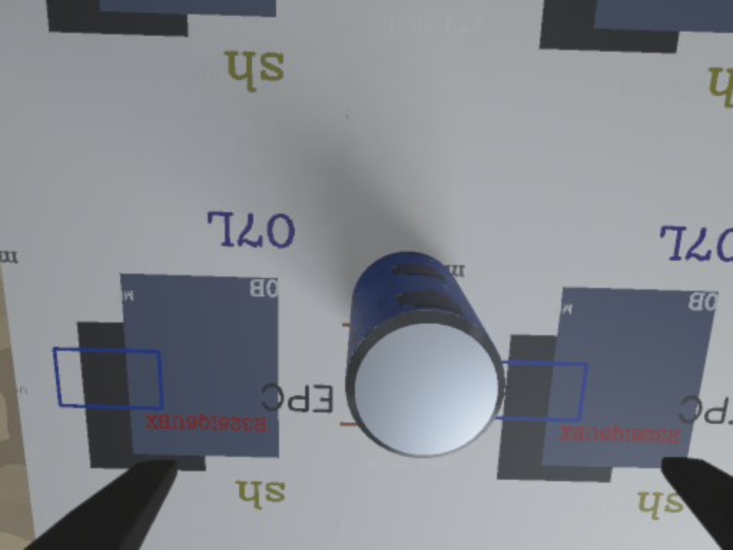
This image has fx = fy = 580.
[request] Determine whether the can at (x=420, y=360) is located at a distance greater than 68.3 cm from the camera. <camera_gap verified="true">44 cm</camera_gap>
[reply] No.
